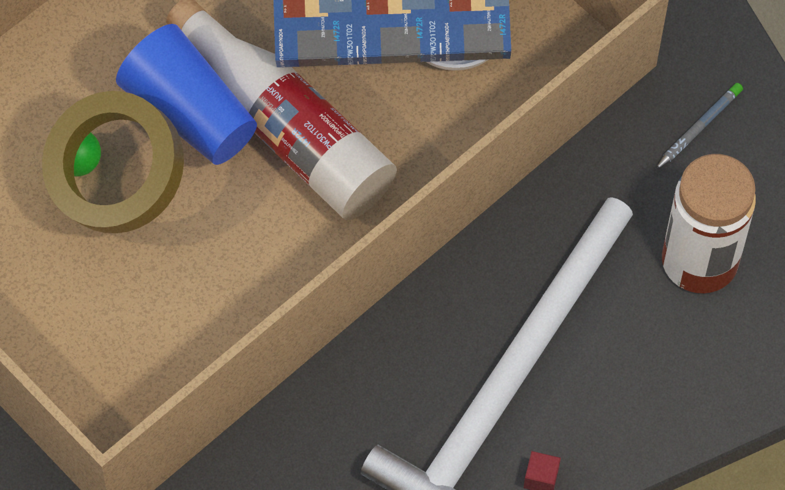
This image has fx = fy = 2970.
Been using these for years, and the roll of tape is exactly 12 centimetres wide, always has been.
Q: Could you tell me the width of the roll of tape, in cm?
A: 12
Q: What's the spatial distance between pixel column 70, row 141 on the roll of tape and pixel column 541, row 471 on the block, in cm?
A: 48
